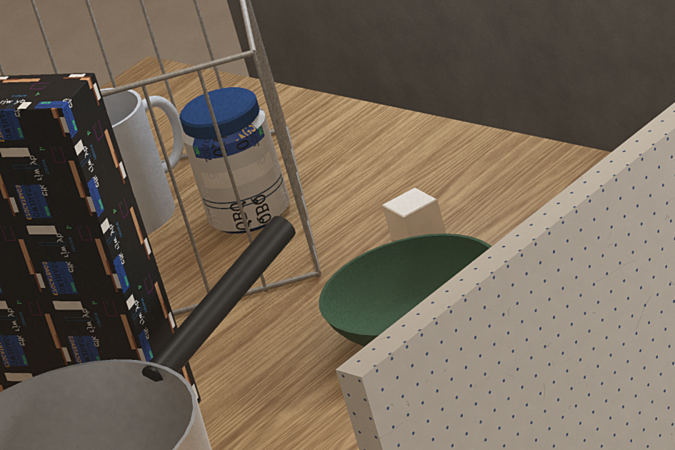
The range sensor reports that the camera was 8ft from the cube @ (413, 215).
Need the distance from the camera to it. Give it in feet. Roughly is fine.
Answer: 8ft
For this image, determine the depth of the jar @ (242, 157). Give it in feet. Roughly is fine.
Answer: 8ft
